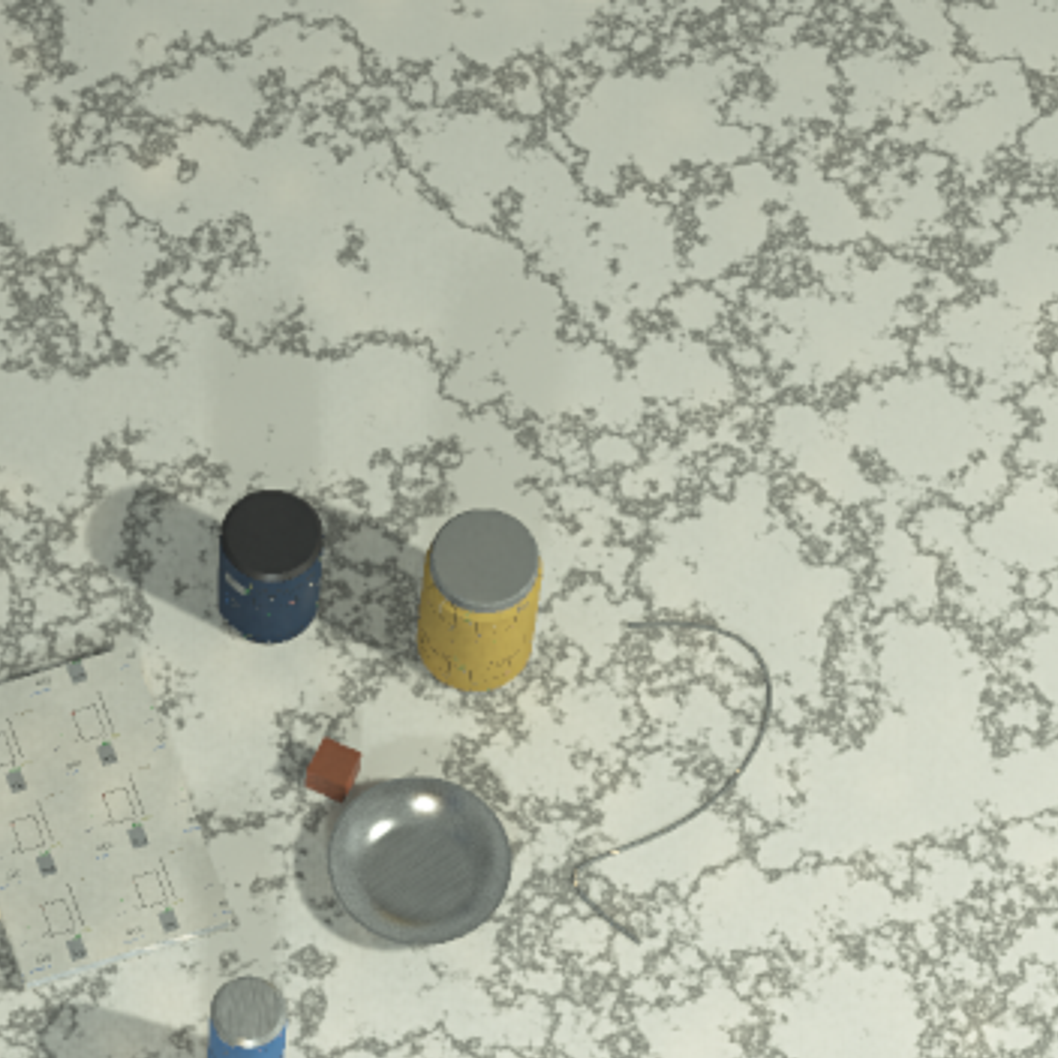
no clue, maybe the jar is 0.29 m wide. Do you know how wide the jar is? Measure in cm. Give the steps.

Distance from the camera ~ 466.5 cm
Edge pixels: (421, 592), (537, 607)
Apparent size = sqrt((537 - 421)**2 + (607 - 592)**2) = 117 px
Focal length ~ 6590 px
Actual size = distance from the camera * apparent size / focal length = 466.5 * 117 / 6590 = 8.3 cm
